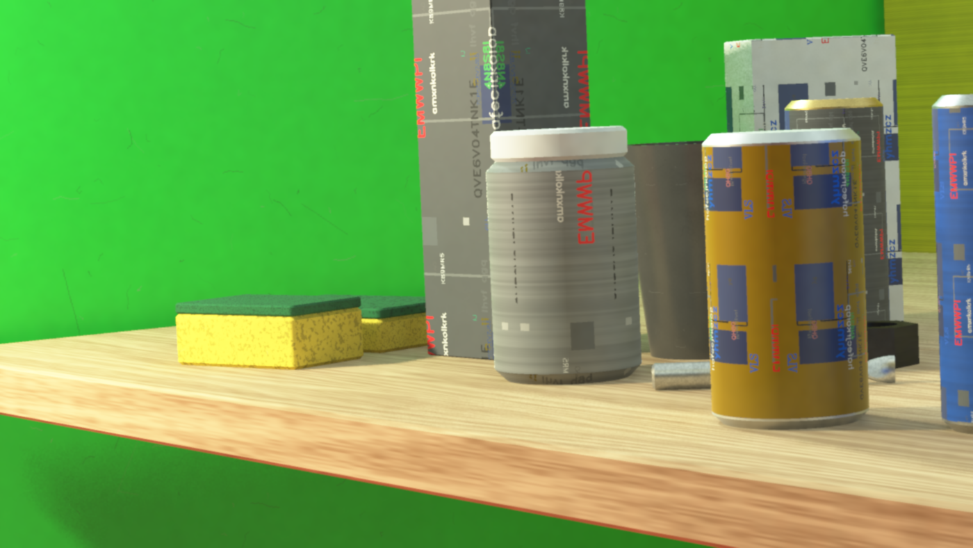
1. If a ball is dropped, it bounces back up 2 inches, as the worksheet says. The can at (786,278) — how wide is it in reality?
2.6 inches, roughly.
